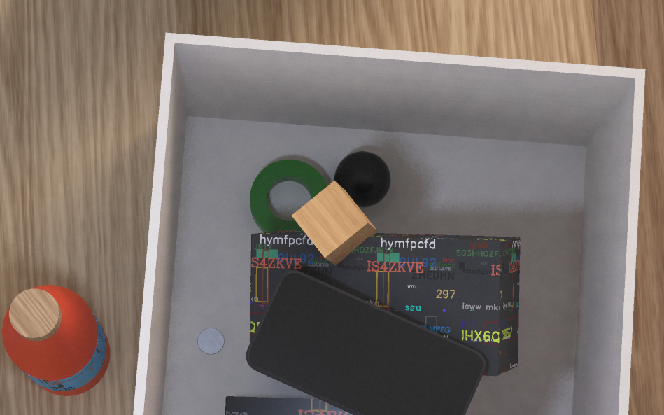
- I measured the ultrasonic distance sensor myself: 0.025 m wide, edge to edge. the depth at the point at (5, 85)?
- around 1.61 m
